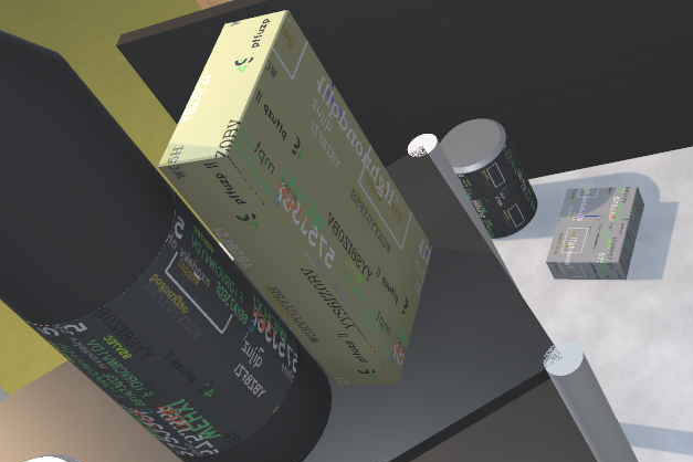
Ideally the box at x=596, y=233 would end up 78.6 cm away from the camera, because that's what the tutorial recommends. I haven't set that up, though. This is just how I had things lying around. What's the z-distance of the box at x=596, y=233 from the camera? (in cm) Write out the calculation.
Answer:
Physical span ~ 7.8 cm
Edges: (557, 224), (634, 242)
Span in the image = sqrt((634 - 557)**2 + (242 - 224)**2) = 79 px
Focal length ~ 1040 px
Depth = focal length * physical span / span in the image = 1040 * 7.8 / 79 = 102.7 cm
